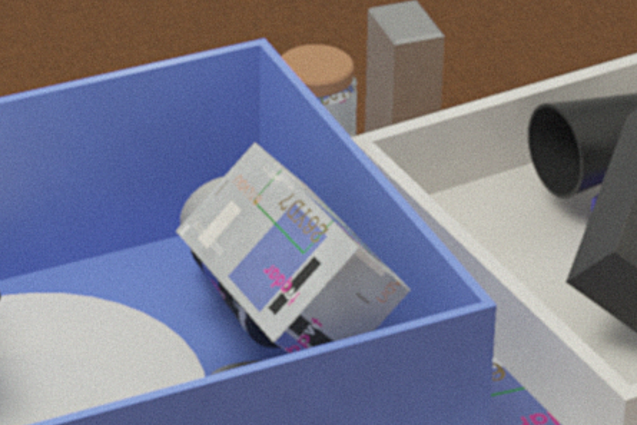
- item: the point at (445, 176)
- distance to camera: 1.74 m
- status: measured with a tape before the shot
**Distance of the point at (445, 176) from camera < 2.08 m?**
Yes.

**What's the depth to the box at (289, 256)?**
It's 1.44 m away.

